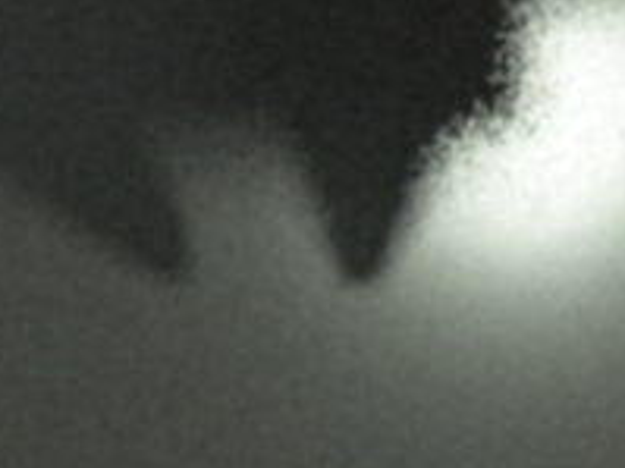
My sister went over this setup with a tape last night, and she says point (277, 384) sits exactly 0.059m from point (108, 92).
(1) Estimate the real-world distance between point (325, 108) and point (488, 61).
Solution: I get 0.027m.
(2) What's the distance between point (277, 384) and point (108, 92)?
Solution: 0.059m, as you mentioned.
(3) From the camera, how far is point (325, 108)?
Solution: The camera is 0.221m from point (325, 108).
